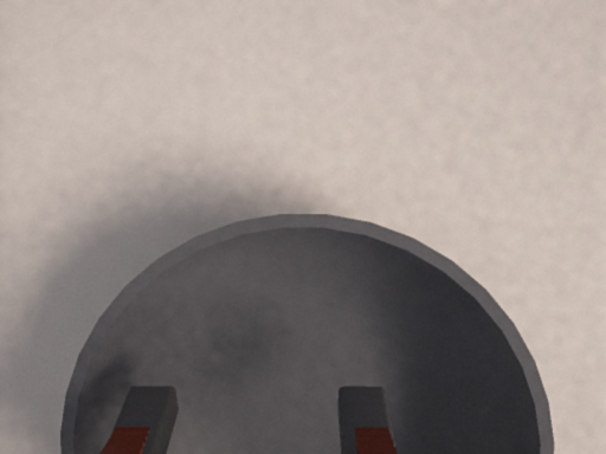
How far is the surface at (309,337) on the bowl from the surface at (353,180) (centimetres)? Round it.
Approximately 5 centimeters.
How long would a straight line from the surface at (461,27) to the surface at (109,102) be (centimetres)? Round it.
Approximately 10 centimeters.
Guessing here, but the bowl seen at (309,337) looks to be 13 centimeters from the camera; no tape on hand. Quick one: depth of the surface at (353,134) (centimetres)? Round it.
Approximately 14 centimeters.
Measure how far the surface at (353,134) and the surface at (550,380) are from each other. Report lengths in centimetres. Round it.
Approximately 9 centimeters.
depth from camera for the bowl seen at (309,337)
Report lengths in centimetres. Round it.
Approximately 14 centimeters.
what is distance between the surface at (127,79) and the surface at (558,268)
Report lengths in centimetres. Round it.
Approximately 13 centimeters.
